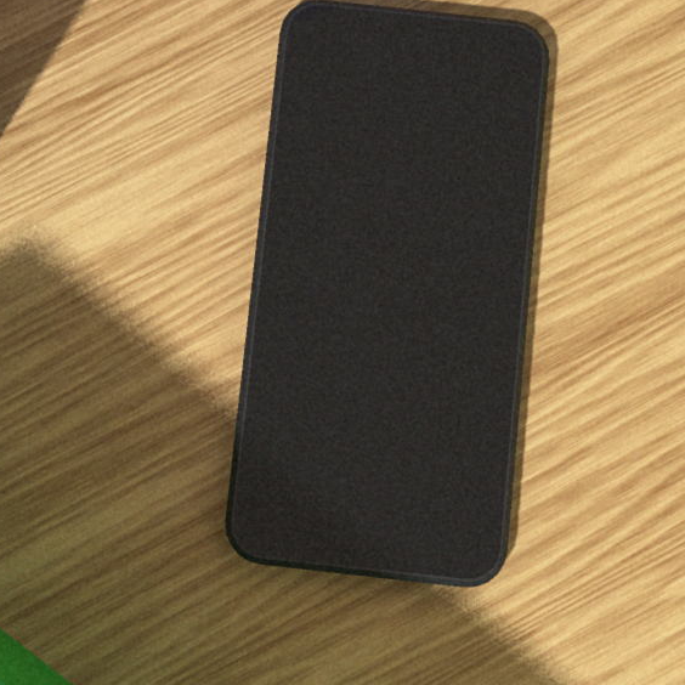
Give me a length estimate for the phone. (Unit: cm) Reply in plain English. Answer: I'd put the phone at 14 centimeters.
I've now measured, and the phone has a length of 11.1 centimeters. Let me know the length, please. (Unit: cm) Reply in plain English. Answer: It's 11.1 centimeters long.
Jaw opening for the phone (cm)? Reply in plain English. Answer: 5.3 centimeters wide.
